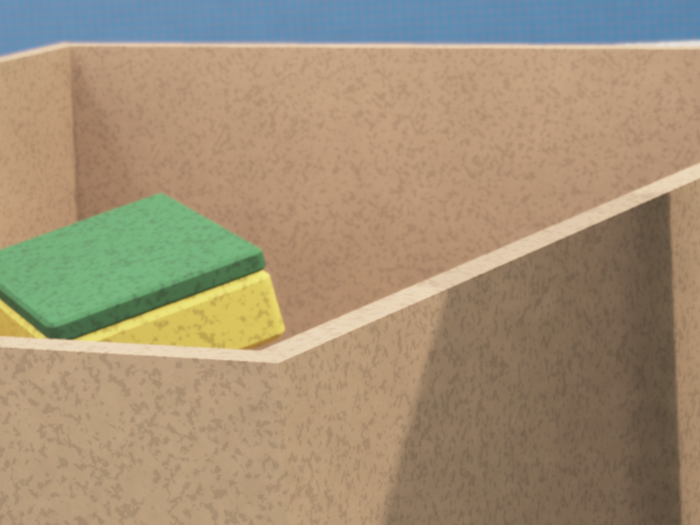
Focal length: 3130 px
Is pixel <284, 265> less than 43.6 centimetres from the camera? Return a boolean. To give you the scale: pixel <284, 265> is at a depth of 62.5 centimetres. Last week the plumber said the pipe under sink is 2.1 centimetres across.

false

